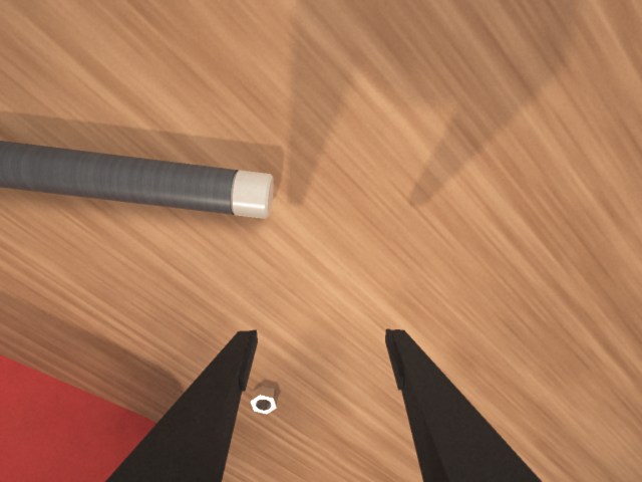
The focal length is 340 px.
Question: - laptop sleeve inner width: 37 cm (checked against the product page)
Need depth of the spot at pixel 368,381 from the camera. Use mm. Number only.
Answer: 192

